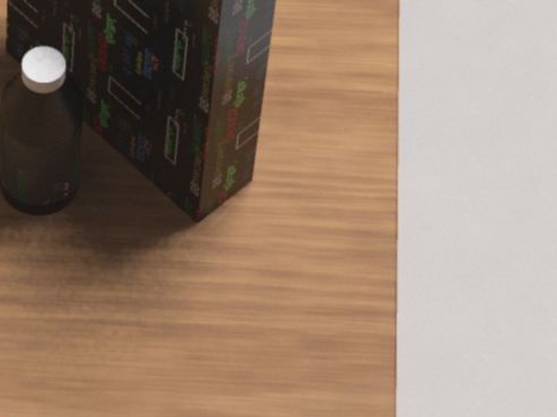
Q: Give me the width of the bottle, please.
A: 0.06 meters
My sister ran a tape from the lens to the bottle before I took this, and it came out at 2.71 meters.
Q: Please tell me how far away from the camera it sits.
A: 2.71 meters
